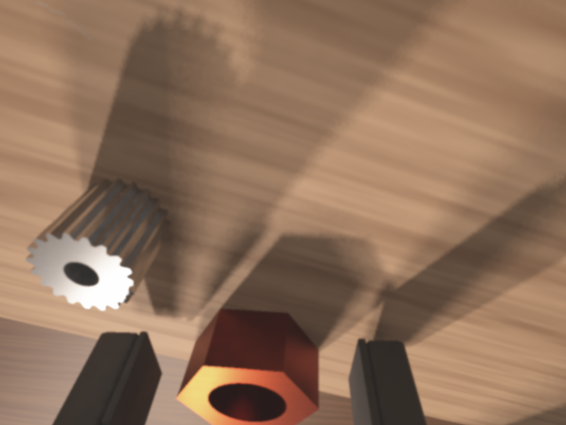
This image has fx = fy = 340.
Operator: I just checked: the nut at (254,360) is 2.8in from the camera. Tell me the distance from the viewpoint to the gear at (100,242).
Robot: approximately 2in
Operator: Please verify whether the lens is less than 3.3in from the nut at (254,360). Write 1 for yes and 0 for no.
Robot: 1
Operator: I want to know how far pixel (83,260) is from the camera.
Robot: approximately 2.1in
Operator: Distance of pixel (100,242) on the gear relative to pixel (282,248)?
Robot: approximately 1.3in
